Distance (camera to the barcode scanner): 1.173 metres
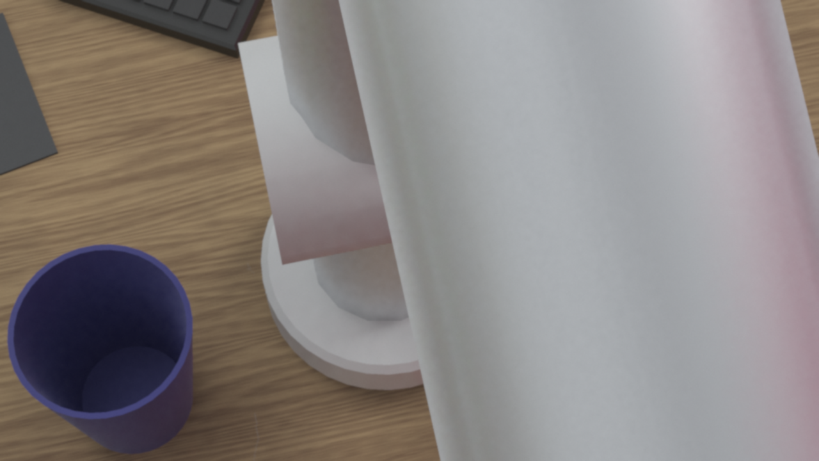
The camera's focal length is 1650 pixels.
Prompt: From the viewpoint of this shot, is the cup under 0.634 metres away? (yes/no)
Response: No.

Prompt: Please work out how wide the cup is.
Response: 0.089 metres.

